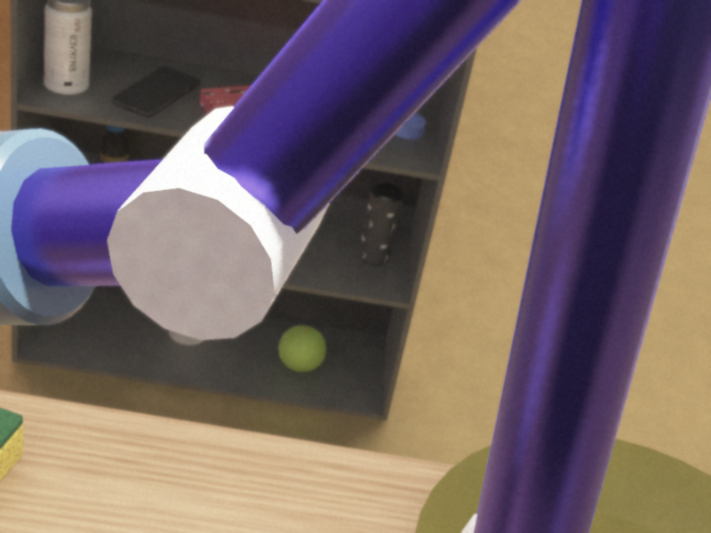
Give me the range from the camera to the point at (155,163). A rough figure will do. roughly 38 cm
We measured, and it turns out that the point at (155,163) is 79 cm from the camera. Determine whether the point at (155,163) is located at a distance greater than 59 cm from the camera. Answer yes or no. yes
